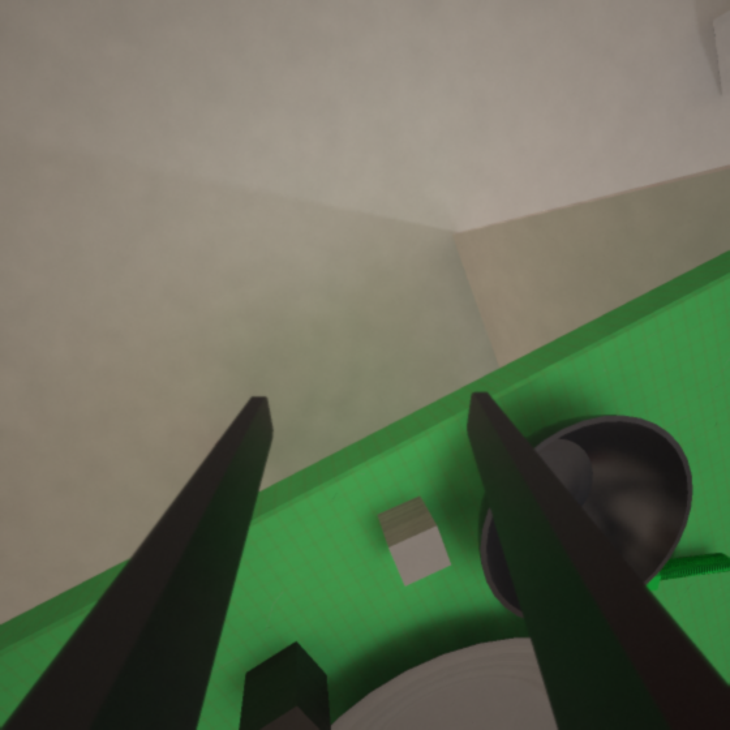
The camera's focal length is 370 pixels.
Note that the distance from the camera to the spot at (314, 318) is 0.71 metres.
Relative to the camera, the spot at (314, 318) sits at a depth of 0.71 metres.
